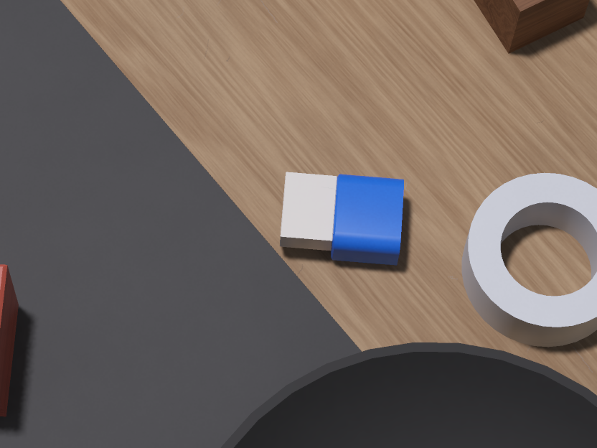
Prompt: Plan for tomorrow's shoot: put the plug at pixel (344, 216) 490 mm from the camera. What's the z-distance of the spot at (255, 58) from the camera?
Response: Relative to the camera, the spot at (255, 58) sits at a depth of 674 mm.

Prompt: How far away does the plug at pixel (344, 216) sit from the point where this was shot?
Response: In camera coordinates, the plug at pixel (344, 216) has a depth of 634 mm.

